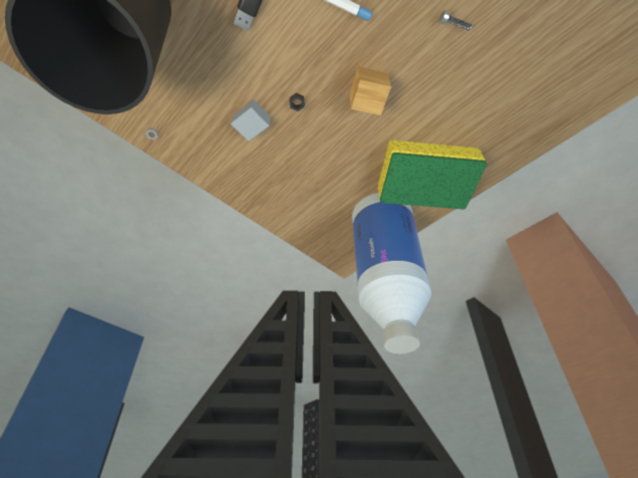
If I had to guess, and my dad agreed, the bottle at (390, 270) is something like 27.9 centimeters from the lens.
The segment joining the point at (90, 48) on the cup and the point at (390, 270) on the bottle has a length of 28.9 centimeters.
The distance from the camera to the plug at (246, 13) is 30.8 centimeters.
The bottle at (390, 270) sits 36.8 centimeters from the camera.
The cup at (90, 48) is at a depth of 29.6 centimeters.
